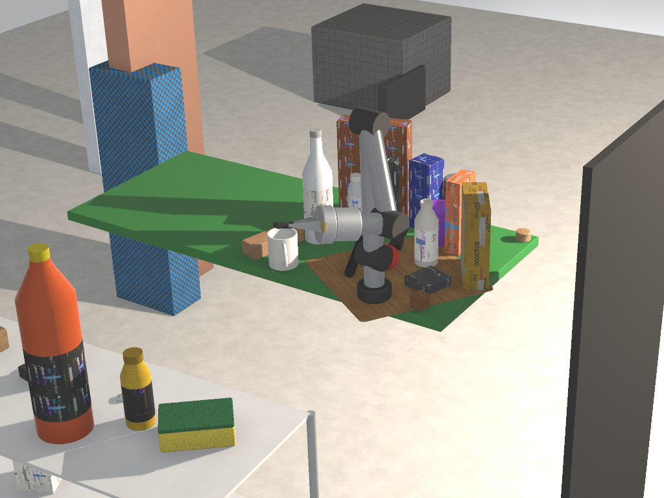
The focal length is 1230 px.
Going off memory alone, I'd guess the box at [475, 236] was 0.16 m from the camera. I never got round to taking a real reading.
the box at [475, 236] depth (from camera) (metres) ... 2.86
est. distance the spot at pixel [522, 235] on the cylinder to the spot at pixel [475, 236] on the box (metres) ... 0.32
